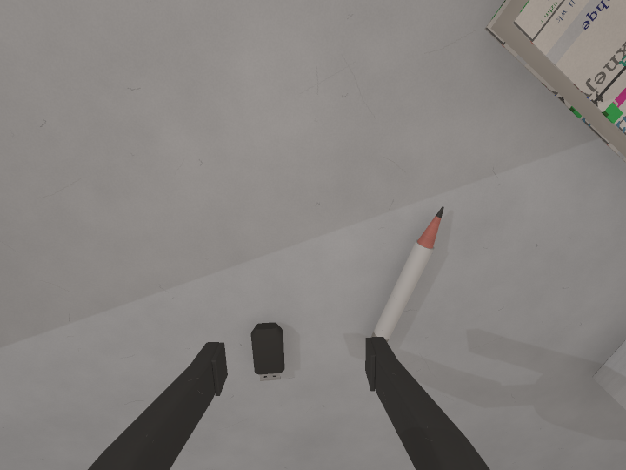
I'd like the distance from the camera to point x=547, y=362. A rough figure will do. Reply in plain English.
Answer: Point x=547, y=362 has a depth from the camera of 0.26 m.
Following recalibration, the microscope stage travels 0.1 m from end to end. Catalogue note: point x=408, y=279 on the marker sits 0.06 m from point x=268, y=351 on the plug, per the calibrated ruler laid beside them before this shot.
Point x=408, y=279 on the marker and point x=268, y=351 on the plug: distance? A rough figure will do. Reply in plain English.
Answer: In the real scene, point x=408, y=279 on the marker and point x=268, y=351 on the plug are separated by 0.06 m, point to point.
